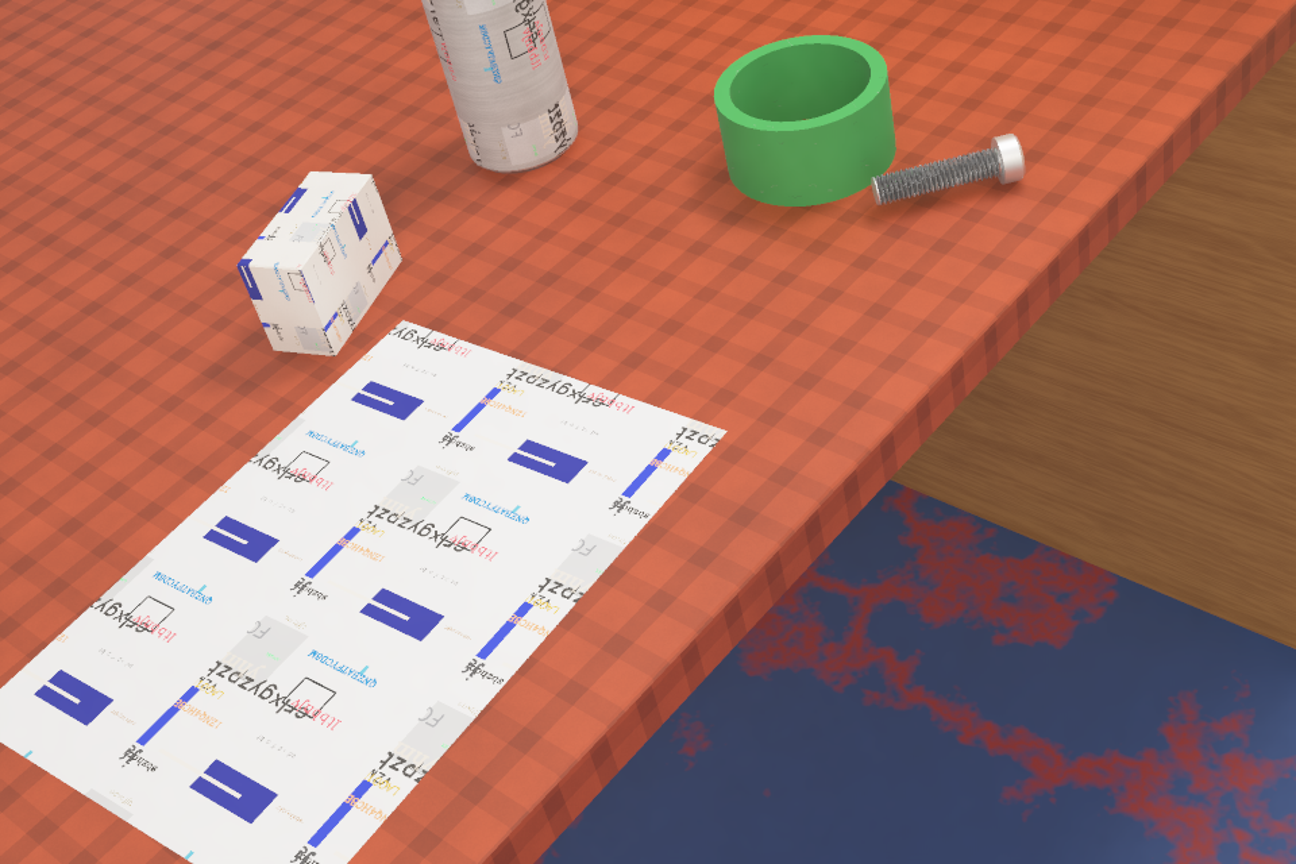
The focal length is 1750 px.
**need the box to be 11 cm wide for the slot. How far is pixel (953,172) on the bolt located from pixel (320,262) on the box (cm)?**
32.9 centimetres

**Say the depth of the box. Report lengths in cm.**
89.5 centimetres

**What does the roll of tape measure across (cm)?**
8.9 centimetres

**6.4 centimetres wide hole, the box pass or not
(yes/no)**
No

